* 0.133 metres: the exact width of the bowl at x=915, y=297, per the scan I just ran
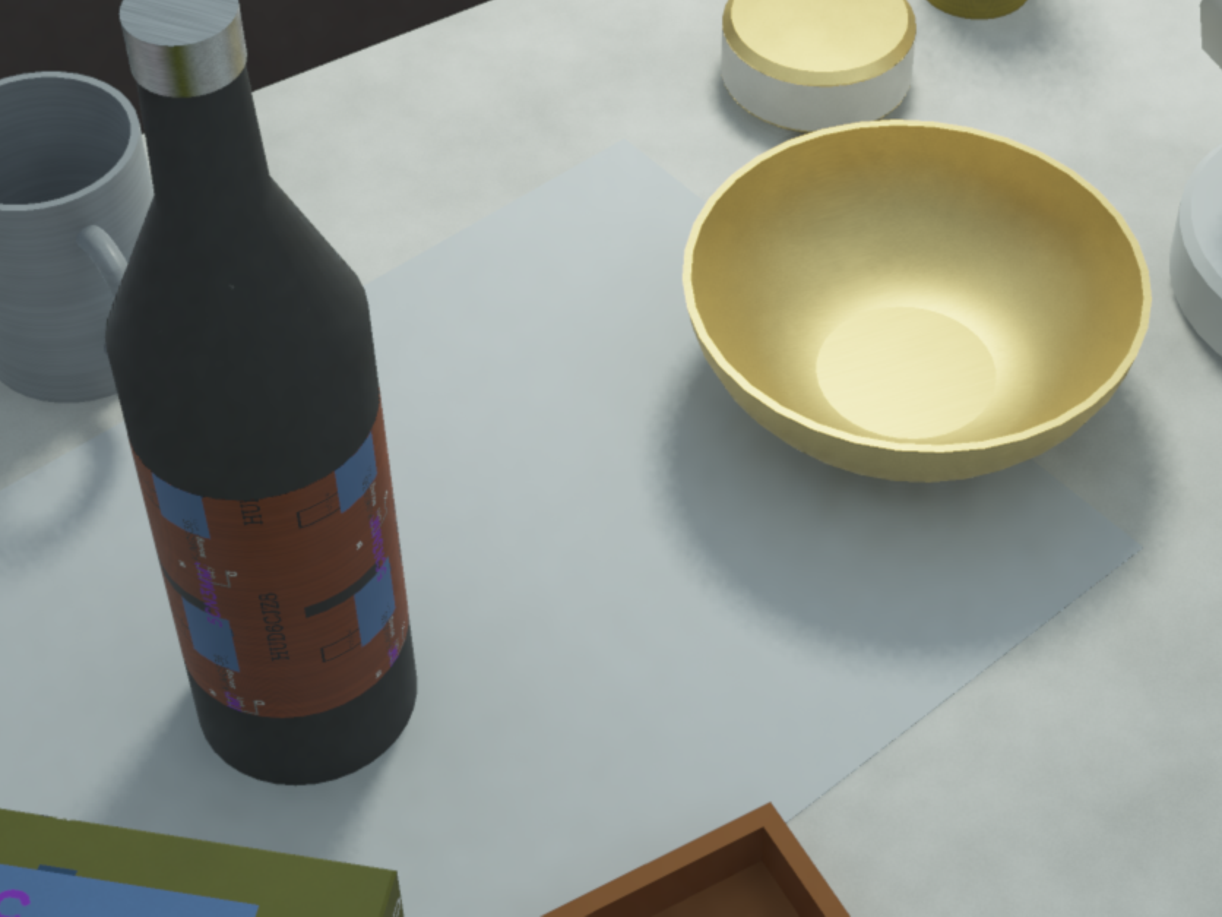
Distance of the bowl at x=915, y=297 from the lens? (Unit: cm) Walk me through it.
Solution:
Actual size = 13.3 cm (as stated)
Endpoints: (685, 287), (1147, 315)
Size in pixels = sqrt((1147 - 685)^2 + (315 - 287)^2) = 463 px
Focal length ≈ 2380 px
Distance from the camera = focal length * actual size / size in pixels = 2380 * 13.3 / 463 = 68.4 cm
